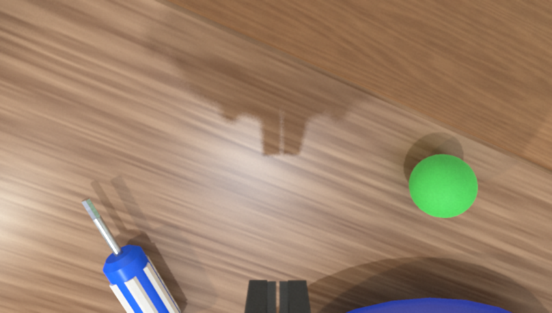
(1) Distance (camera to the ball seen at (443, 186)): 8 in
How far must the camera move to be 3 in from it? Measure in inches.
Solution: 5 in
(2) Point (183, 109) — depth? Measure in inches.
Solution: about 9 in
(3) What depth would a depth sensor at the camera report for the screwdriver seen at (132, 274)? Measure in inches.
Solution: about 9 in
